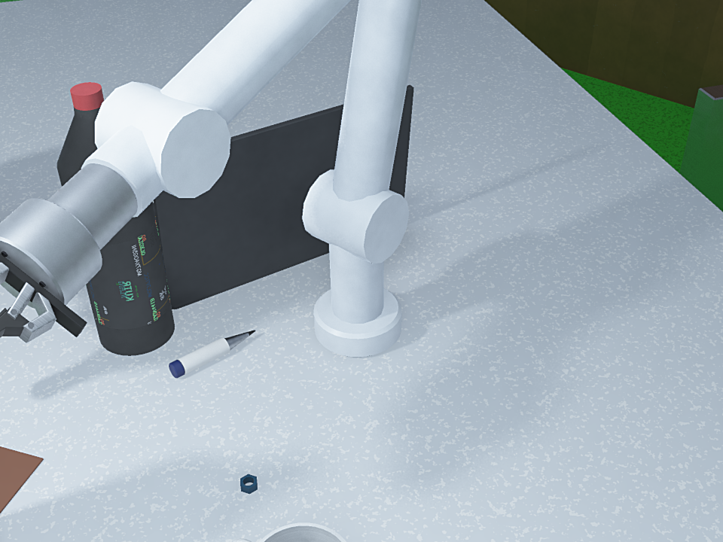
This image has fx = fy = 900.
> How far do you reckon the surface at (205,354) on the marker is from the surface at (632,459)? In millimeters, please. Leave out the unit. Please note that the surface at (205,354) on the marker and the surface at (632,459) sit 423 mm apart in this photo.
423
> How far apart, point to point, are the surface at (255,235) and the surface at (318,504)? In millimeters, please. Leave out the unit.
331
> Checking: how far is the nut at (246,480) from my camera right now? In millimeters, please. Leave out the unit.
800
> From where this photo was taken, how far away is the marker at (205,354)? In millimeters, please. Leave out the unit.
917
